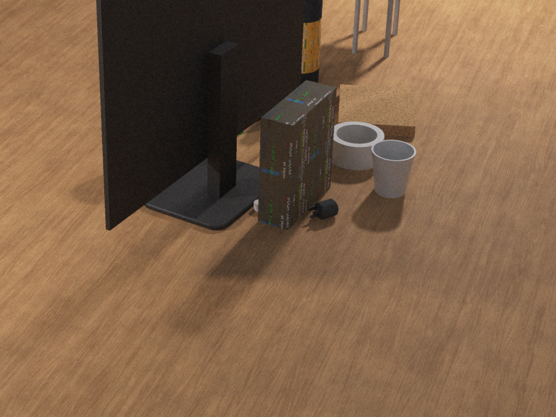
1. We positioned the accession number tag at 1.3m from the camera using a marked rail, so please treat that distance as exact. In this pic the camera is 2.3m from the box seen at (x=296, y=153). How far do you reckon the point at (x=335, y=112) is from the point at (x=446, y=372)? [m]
0.92m.
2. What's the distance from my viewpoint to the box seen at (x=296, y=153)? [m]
2.3m.
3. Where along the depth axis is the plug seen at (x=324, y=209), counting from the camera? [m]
2.38m.
